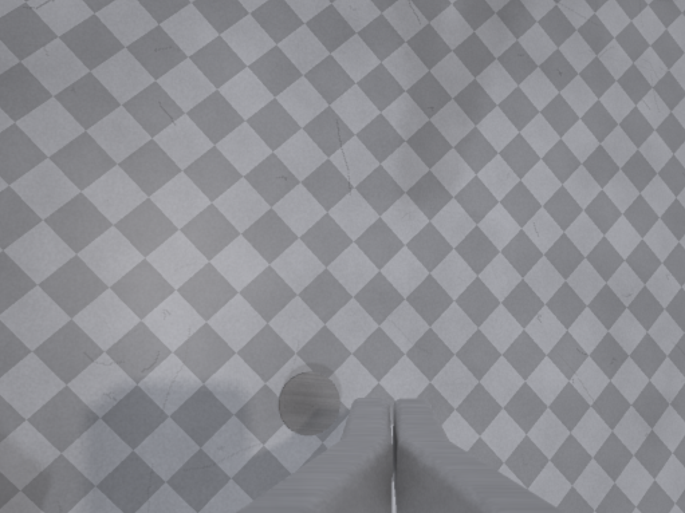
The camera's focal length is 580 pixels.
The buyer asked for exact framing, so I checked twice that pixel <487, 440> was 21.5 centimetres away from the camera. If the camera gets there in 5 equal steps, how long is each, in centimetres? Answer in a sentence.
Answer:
That would be 4.3 centimetres.
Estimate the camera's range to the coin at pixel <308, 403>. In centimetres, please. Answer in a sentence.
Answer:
The depth of the coin at pixel <308, 403> is 19.7 centimetres.
